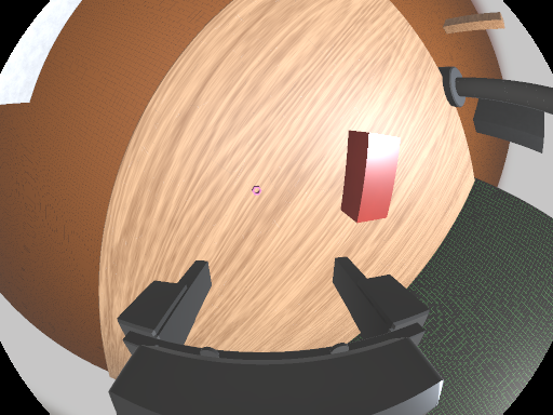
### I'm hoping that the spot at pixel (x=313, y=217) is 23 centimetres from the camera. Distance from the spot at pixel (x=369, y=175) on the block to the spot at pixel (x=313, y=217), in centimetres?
9.4

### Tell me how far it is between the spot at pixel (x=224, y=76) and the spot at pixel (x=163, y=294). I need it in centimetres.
19.8

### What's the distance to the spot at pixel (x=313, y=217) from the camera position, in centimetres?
25.5

